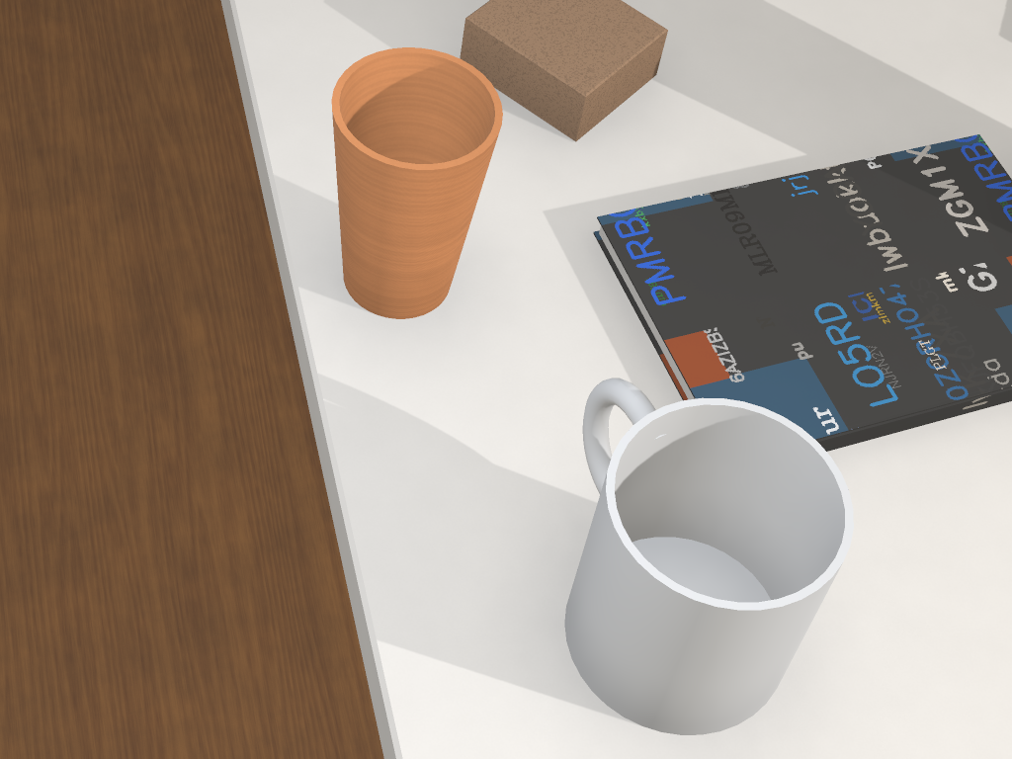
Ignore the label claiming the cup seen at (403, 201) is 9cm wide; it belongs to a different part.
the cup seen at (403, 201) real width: 6cm
